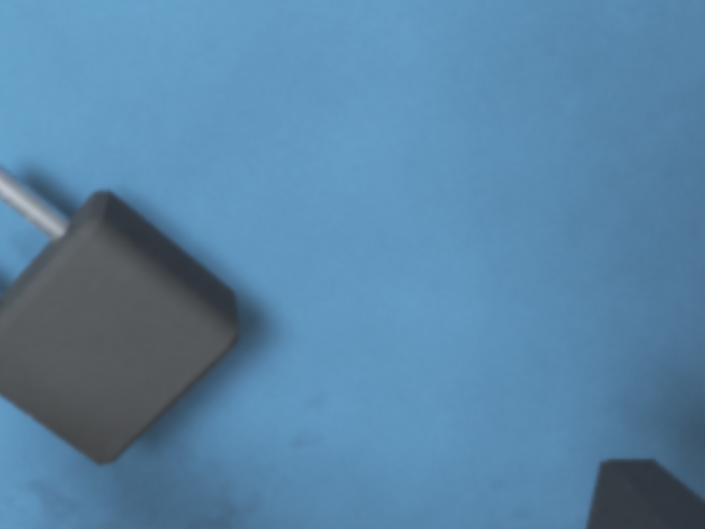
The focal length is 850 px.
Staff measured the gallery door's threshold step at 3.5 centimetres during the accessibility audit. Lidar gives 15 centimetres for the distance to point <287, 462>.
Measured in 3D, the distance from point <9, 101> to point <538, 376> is 10 centimetres.
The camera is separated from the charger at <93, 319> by 11 centimetres.
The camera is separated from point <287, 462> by 15 centimetres.
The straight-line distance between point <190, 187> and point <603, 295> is 7 centimetres.
